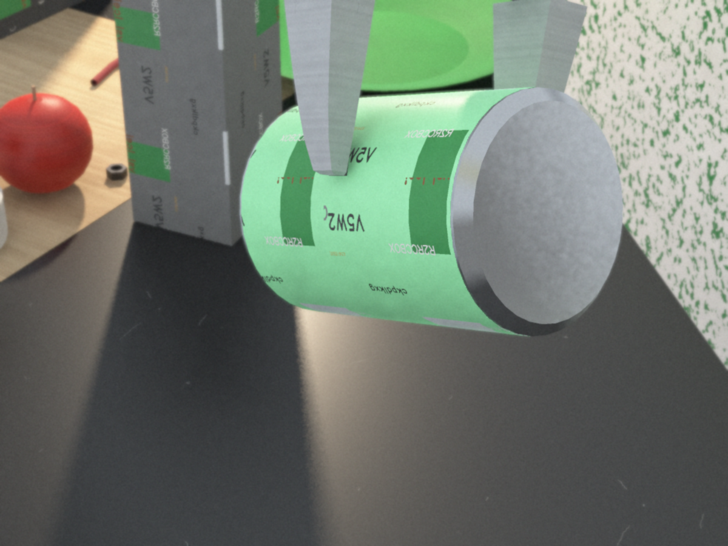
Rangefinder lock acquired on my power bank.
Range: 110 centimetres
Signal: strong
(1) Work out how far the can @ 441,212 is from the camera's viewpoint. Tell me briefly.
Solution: About 39.8 centimetres from the camera.
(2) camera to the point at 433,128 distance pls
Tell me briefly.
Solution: The point at 433,128 sits about 41.3 centimetres away.
